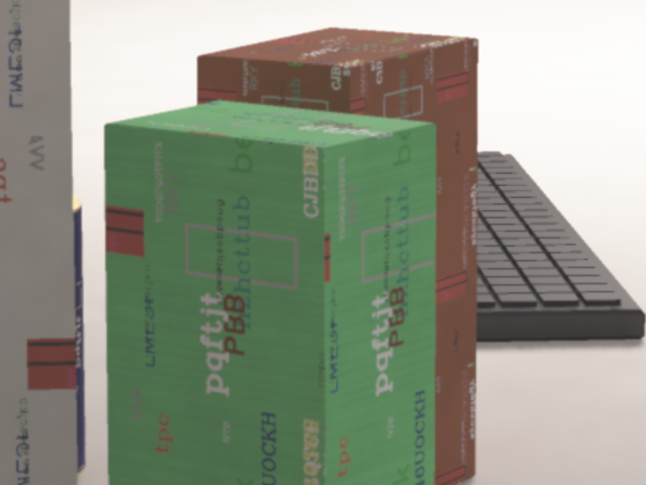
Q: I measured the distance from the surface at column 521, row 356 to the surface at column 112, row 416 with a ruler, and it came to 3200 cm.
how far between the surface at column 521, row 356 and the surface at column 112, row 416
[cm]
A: That 3200 cm doesn't fit this picture. I'd estimate 40.4 cm.
